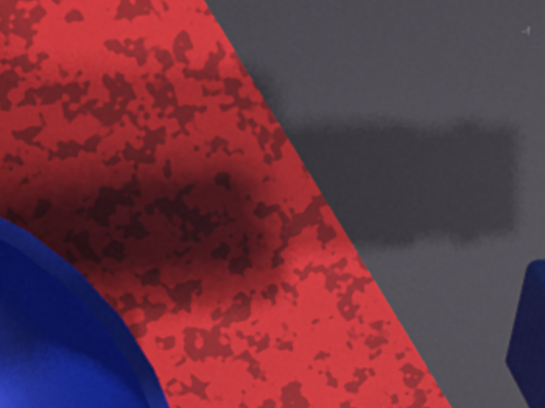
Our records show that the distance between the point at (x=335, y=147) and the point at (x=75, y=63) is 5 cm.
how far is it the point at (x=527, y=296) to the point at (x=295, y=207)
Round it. Straight line: 5 cm.
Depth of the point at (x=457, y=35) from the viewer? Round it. That's 15 cm.
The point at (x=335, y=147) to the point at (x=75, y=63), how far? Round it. Straight line: 5 cm.
